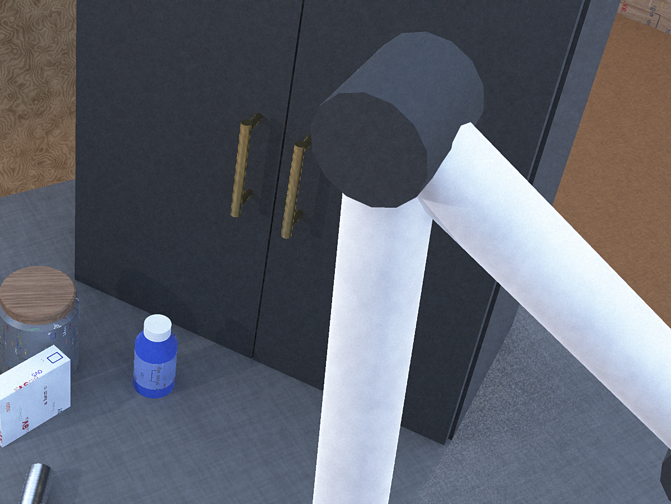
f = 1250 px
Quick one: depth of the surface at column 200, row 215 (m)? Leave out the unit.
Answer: 1.38
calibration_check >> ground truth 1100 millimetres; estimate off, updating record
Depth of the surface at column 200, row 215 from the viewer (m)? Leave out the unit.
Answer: 1.1
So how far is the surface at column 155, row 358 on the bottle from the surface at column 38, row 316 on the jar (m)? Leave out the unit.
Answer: 0.11
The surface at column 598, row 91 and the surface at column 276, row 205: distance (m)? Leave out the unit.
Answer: 1.84
